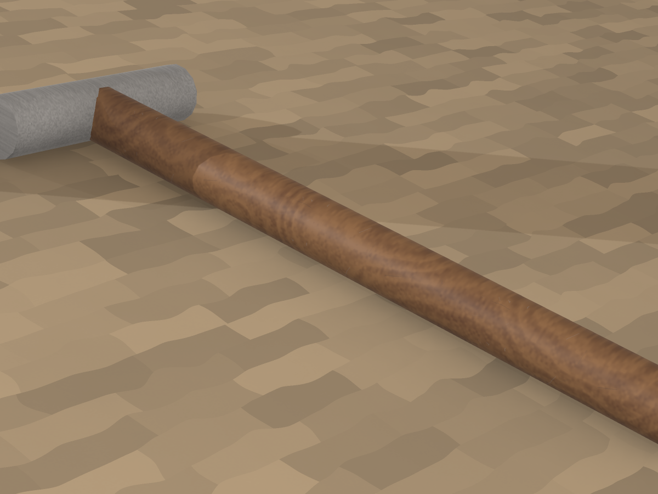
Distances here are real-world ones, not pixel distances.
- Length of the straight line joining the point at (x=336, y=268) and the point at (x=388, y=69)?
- 0.293 m.
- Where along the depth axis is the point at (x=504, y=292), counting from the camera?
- 0.54 m.
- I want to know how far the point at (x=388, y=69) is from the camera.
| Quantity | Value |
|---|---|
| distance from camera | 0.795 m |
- 0.795 m.
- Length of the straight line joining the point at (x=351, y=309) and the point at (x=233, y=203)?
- 0.069 m.
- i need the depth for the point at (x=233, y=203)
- 0.561 m.
